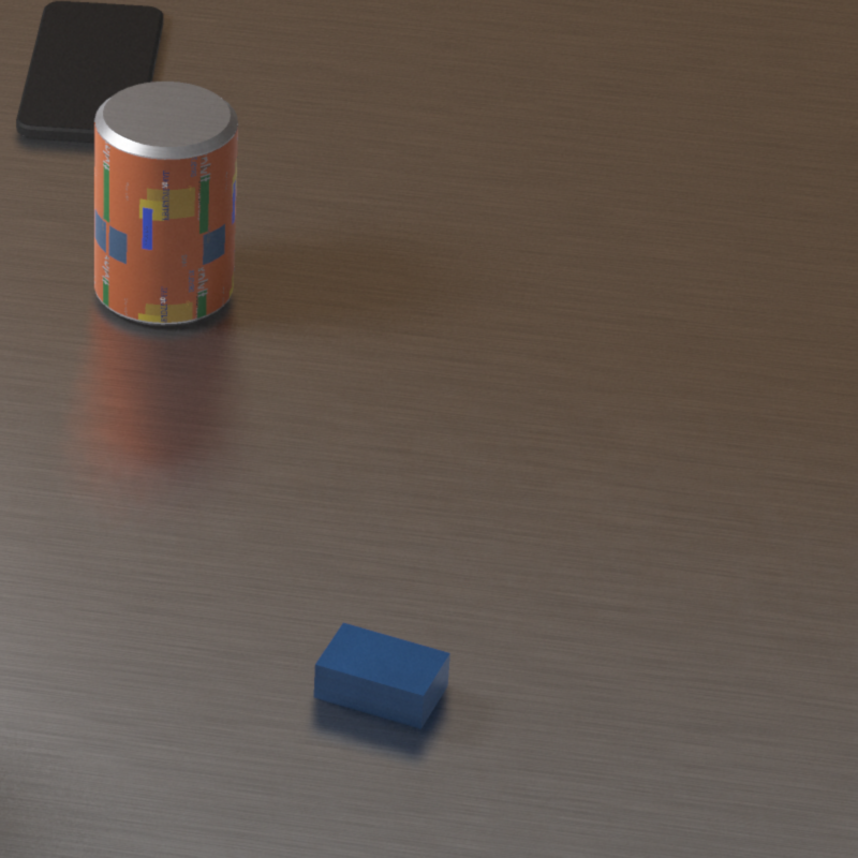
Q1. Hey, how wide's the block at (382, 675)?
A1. 0.04 m

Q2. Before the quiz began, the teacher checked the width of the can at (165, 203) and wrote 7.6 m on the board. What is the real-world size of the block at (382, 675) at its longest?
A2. 0.06 m

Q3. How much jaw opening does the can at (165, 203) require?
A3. About 0.07 m, going by the photo. Is 7.6 m a typo?

